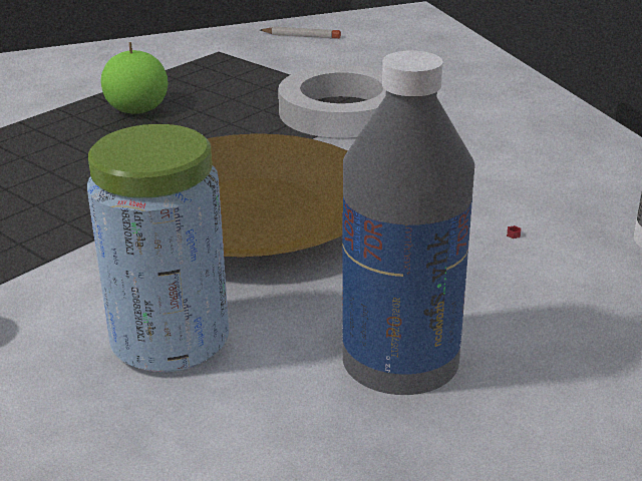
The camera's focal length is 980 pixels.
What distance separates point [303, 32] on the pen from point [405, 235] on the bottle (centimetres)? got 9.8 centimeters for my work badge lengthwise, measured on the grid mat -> About 63.1 centimeters.
